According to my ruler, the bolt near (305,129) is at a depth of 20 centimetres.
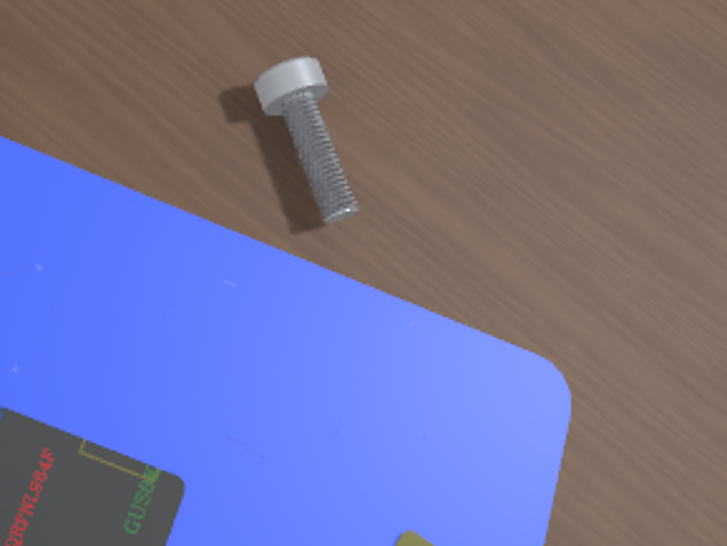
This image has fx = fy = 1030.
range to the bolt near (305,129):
20 centimetres.
